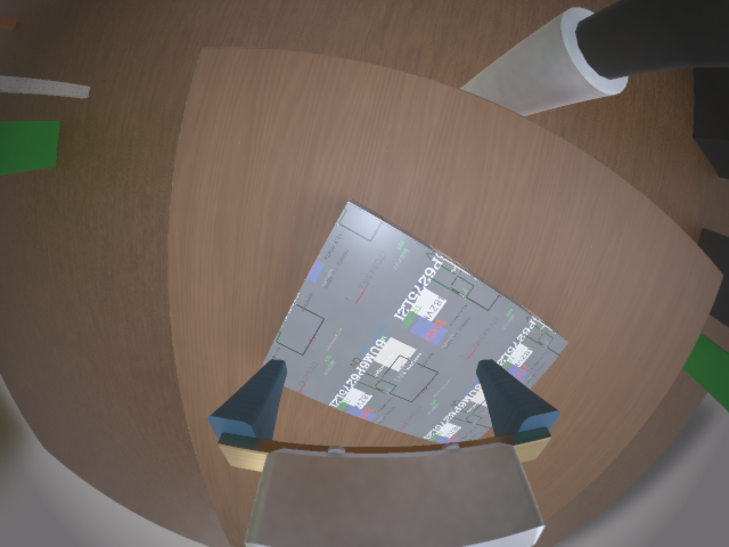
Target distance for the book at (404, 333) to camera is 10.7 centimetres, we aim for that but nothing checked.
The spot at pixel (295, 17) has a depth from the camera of 63.2 centimetres.
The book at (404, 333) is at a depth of 21.7 centimetres.
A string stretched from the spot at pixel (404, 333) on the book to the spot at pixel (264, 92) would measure 21.5 centimetres.
